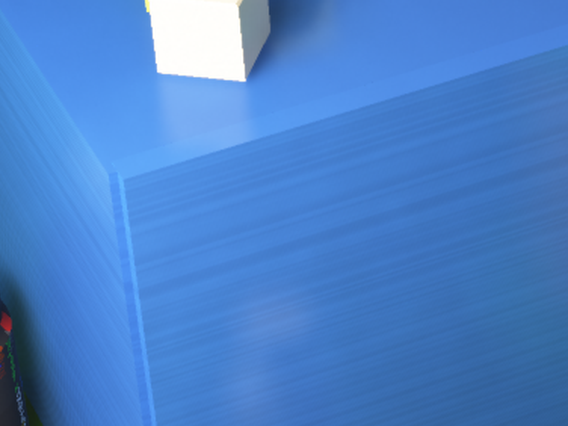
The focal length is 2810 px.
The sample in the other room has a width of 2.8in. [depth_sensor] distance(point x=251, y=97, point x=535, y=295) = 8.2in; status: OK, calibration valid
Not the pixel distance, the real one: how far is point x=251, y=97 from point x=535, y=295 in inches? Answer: 8.2in.
